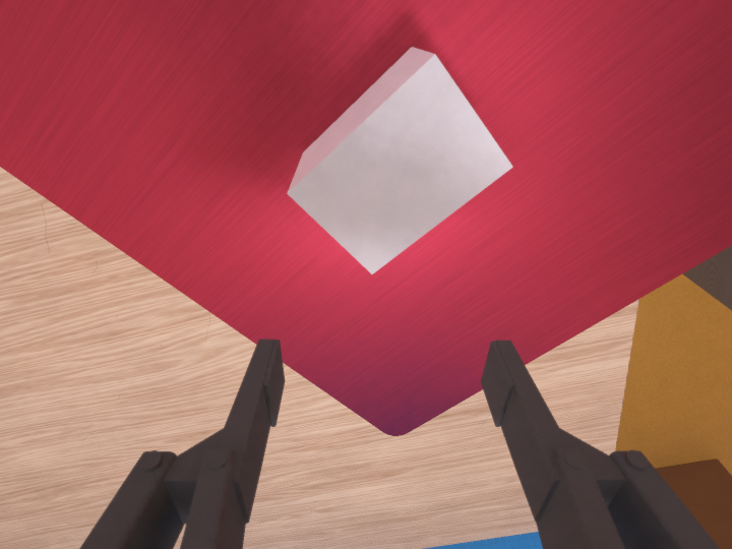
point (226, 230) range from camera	24.2 cm
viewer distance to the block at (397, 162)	15.9 cm
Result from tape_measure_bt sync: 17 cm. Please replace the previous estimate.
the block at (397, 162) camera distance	17 cm
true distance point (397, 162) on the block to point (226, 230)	13.9 cm
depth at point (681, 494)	158.5 cm
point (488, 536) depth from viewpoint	48.8 cm
